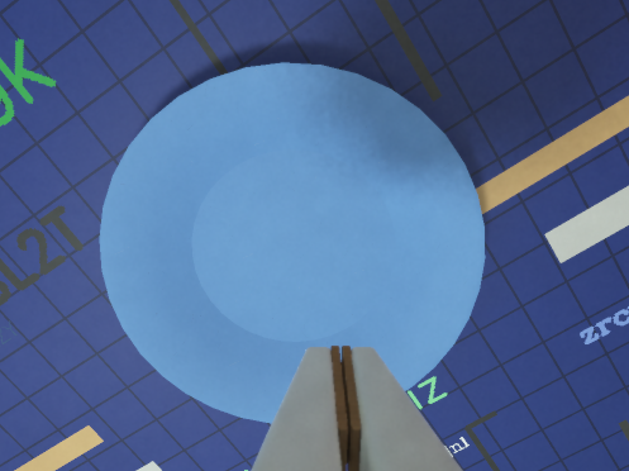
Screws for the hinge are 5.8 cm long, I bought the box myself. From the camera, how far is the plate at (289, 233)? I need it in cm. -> 26.3 cm
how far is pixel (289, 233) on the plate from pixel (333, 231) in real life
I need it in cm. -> 2.2 cm
